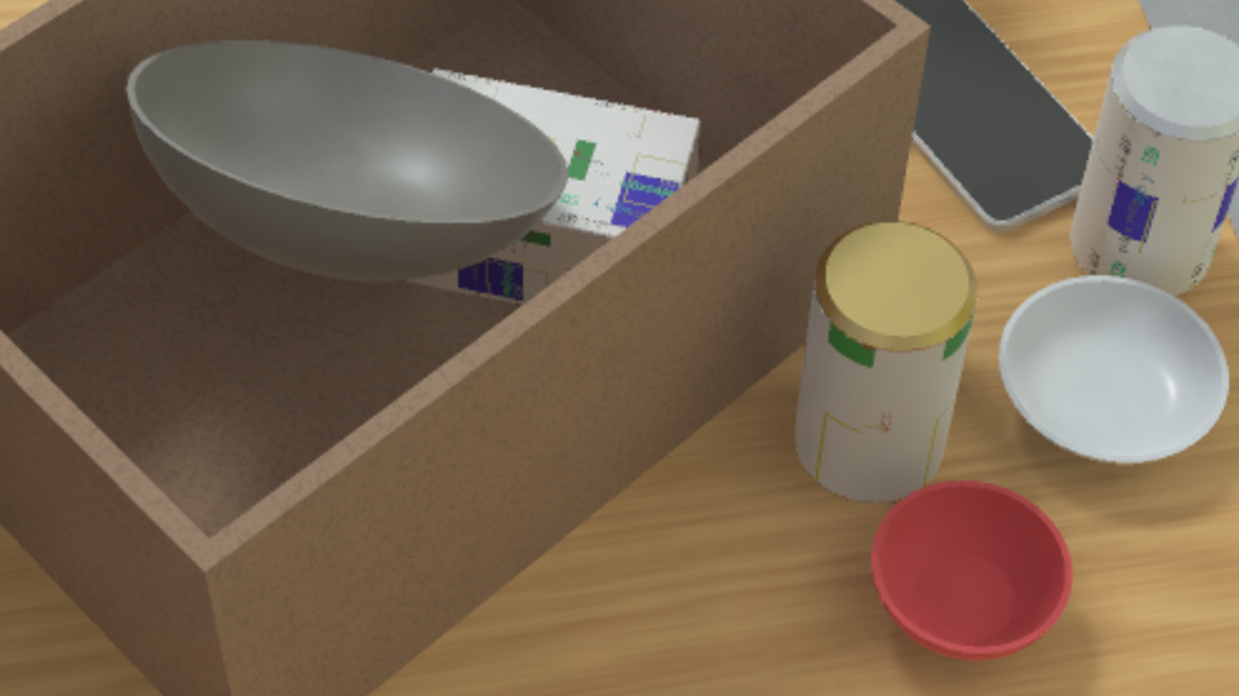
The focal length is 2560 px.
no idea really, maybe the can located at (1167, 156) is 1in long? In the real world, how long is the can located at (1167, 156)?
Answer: 4.6in
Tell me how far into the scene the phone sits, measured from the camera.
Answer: 48.8in
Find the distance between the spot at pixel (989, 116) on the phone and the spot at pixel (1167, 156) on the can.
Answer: 6in
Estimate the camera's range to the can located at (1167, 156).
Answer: 43.2in
